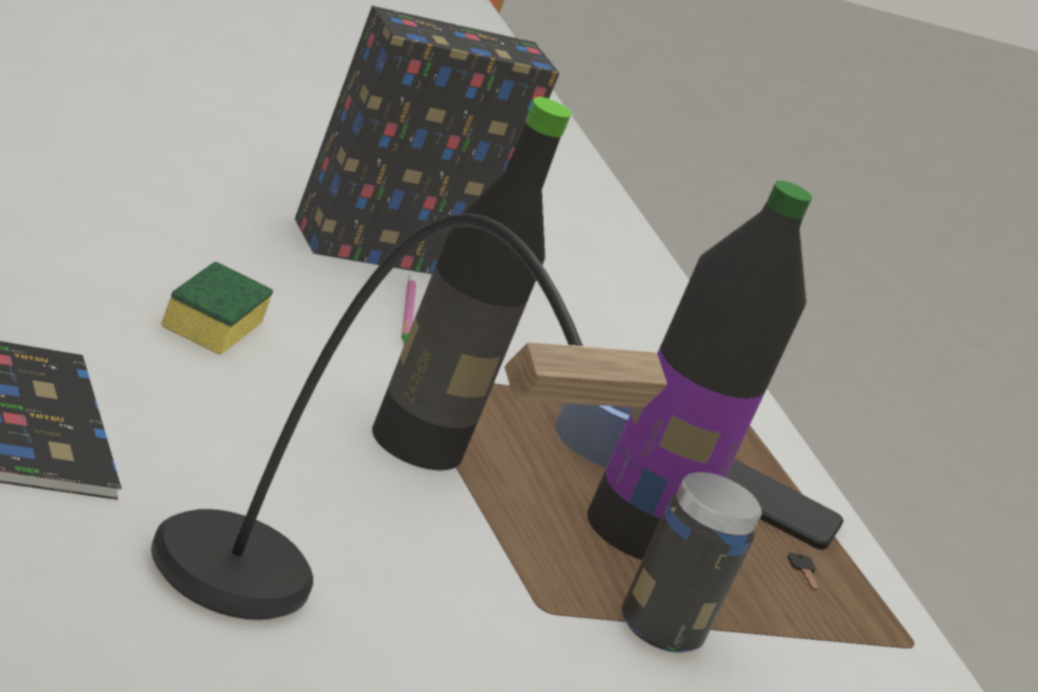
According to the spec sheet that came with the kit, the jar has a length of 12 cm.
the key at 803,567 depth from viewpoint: 185 cm.
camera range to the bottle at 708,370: 171 cm.
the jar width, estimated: 6 cm.
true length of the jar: 12 cm.
